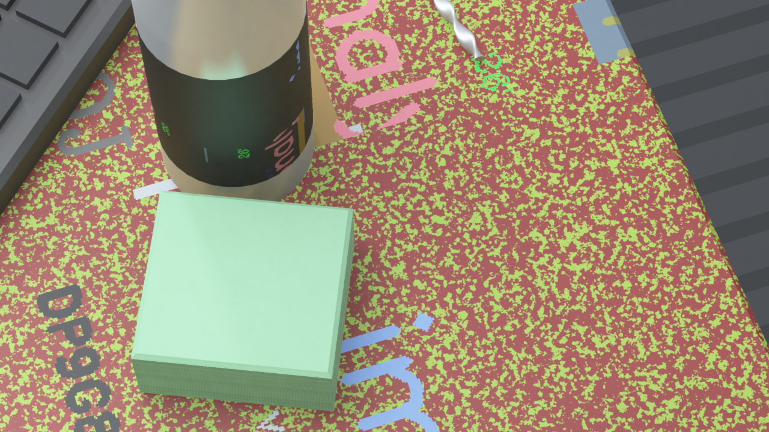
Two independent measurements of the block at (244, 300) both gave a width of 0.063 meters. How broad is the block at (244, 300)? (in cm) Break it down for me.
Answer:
Real size = 6.3 cm, as given
There's nothing to calculate: the width is 6.3 cm.
